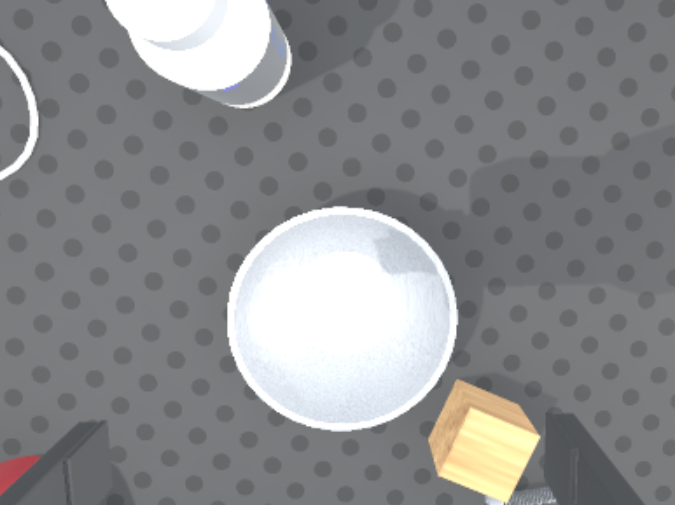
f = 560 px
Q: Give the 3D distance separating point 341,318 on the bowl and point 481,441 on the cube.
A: 0.084 metres
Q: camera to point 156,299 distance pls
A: 0.276 metres
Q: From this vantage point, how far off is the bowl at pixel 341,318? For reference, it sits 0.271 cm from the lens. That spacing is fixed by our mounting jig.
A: It looks closer to 0.271 metres, so I'd double-check that 0.271 cm.
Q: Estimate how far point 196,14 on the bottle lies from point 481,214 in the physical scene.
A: 0.164 metres
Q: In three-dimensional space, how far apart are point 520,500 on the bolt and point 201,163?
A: 0.228 metres
